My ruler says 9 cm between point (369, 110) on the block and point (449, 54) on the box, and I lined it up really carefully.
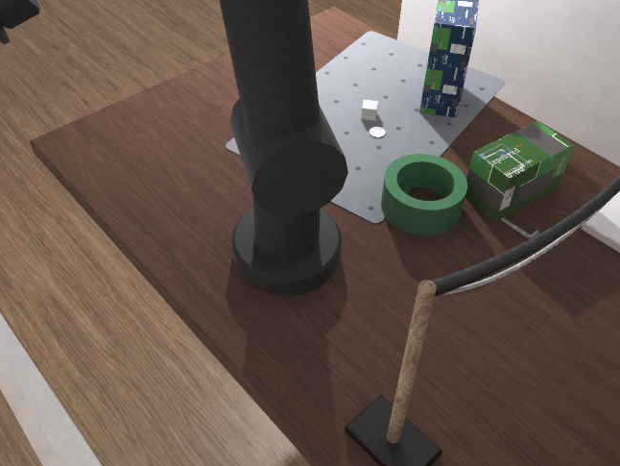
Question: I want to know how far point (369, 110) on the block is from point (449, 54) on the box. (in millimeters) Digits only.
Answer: 90

